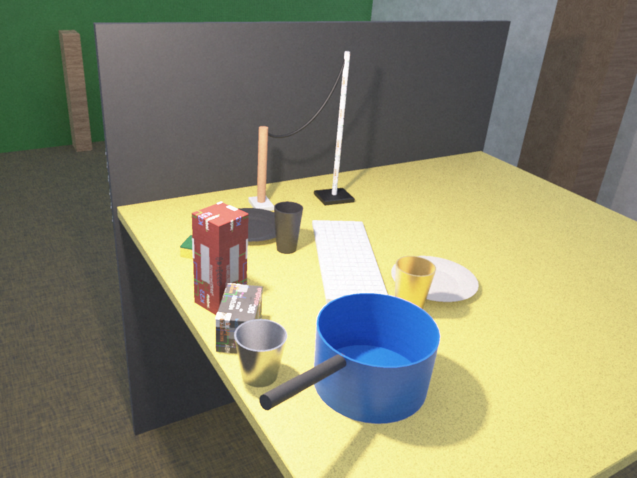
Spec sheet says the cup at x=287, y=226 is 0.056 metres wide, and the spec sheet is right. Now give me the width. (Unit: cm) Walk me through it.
Real span ≈ 5.6 cm (as stated)
No estimate is needed, so the answer is 5.6 cm.
